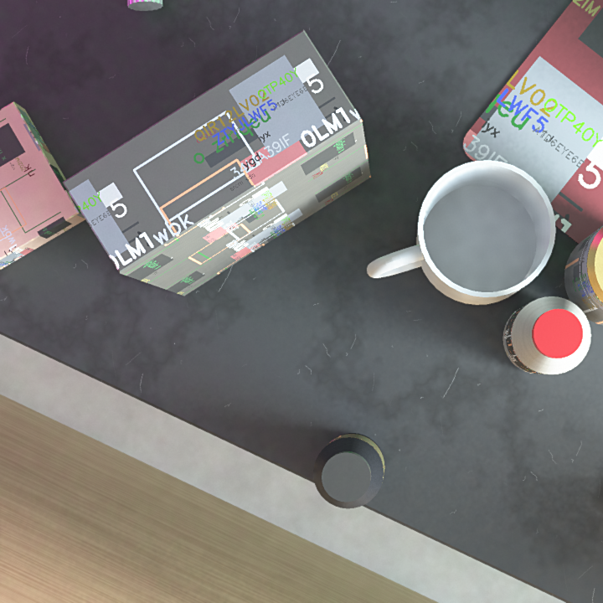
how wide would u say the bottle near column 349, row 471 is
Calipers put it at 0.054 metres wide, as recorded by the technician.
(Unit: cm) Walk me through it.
Real size ≈ 5.4 cm (given)
There's nothing to calculate: the width is 5.4 cm.
